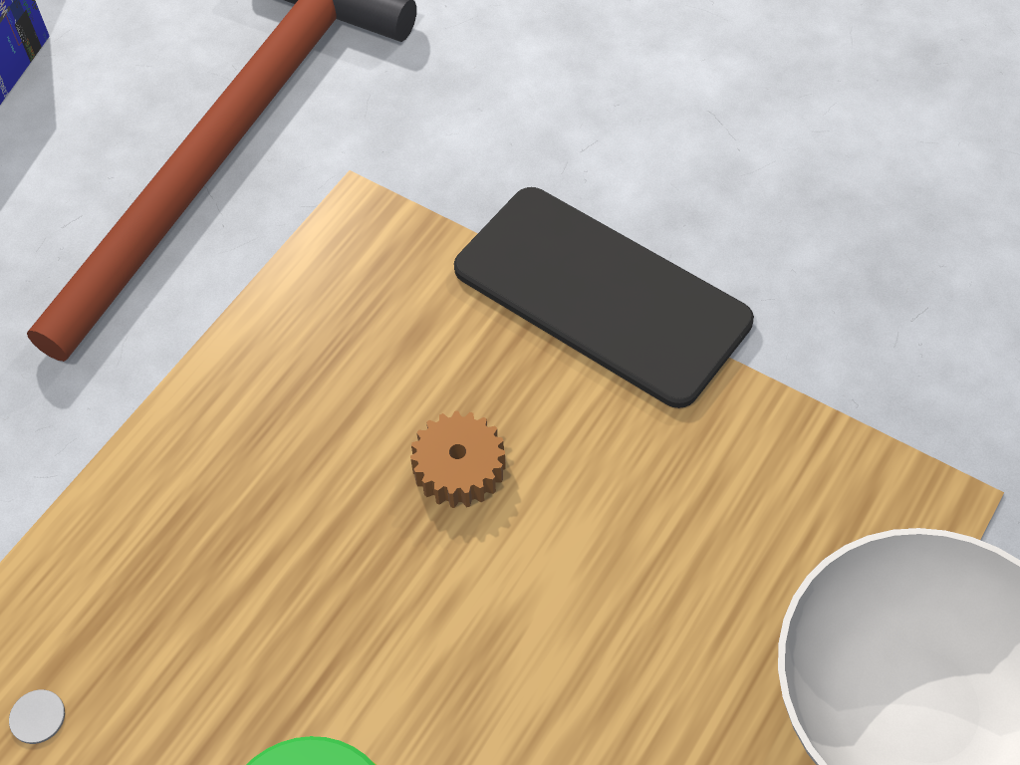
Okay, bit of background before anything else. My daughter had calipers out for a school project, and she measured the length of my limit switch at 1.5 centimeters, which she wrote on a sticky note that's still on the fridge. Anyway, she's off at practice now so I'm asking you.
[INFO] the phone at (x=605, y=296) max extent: 15.5 centimeters
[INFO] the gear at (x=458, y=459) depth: 70.1 centimeters
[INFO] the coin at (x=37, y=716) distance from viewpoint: 64.9 centimeters
